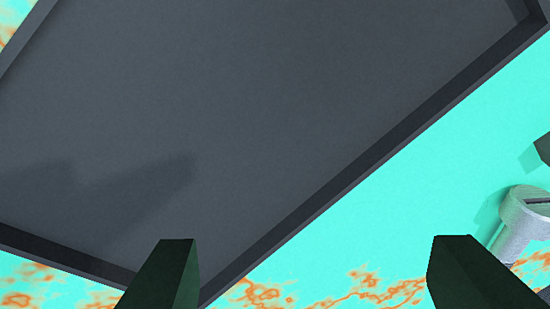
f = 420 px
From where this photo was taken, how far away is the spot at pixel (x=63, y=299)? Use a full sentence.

Along the camera's viewing axis, the spot at pixel (x=63, y=299) is 27 cm out.

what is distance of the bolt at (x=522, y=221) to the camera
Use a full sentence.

The distance between the lens and the bolt at (x=522, y=221) is 28.4 cm.

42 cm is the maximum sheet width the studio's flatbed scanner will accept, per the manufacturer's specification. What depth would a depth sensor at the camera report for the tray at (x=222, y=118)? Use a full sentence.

The camera is separated from the tray at (x=222, y=118) by 21.1 cm.

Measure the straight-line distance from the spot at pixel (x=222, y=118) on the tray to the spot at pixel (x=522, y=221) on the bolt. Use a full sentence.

Measured in 3D, the distance from the spot at pixel (x=222, y=118) on the tray to the spot at pixel (x=522, y=221) on the bolt is 21.6 cm.

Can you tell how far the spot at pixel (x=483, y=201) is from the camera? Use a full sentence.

The camera sees the spot at pixel (x=483, y=201) at a depth of 30.8 cm.

